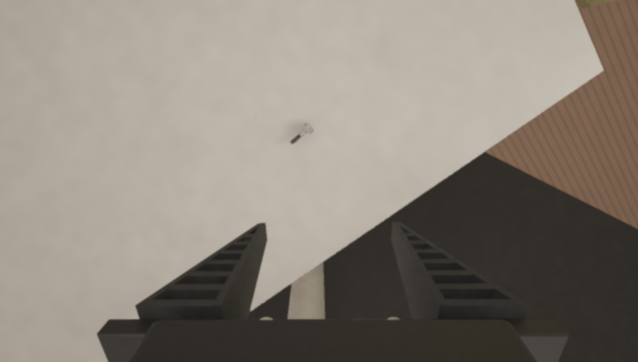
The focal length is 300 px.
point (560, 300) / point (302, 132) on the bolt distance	53.5 cm
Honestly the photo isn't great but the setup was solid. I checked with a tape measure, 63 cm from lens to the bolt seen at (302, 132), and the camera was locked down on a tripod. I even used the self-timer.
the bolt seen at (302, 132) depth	63 cm
